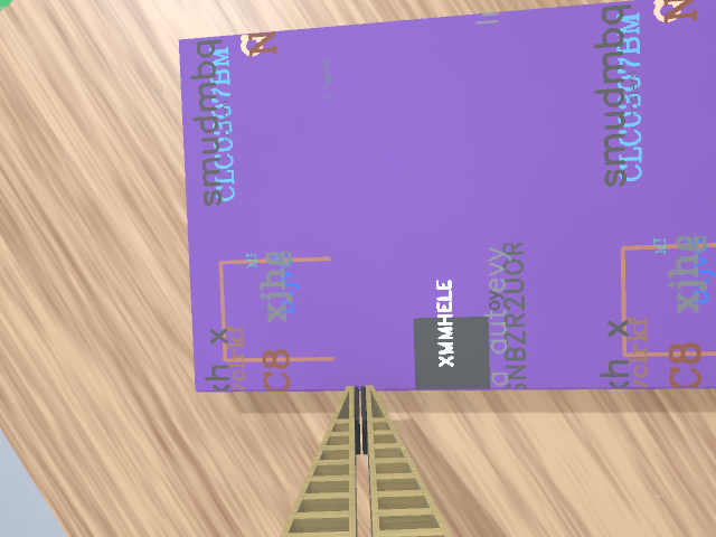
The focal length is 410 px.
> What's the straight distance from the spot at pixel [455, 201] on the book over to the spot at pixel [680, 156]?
76 mm
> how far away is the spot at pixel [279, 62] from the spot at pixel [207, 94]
29 mm
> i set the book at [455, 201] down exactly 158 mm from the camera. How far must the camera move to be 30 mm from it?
128 mm
